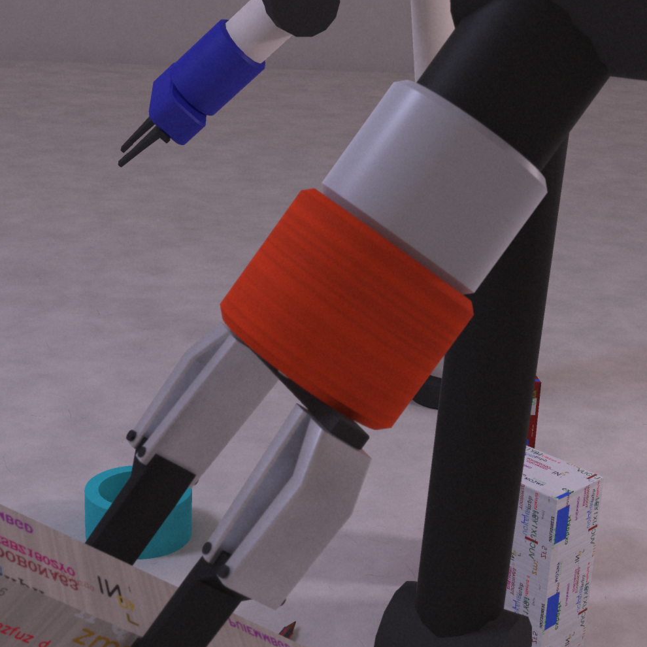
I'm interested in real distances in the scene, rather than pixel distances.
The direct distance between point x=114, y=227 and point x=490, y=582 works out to 62.8 in.
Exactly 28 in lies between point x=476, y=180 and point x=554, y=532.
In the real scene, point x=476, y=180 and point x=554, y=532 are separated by 28 in, point to point.
